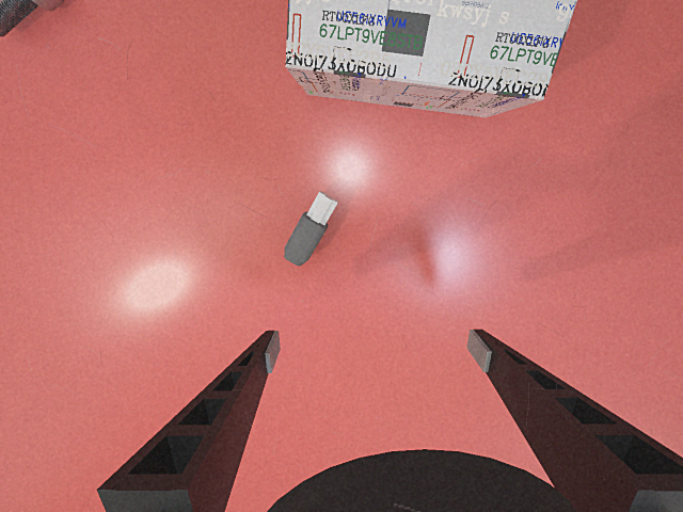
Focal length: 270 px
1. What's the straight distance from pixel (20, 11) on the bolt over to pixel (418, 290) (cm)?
About 25 centimetres.
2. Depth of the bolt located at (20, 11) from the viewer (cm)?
About 13 centimetres.
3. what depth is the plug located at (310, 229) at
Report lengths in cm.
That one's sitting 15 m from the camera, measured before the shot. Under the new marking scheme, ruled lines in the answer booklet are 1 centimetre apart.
About 15 centimetres, going by the photo. Is 15 m a typo?
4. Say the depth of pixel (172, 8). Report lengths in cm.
About 13 centimetres.
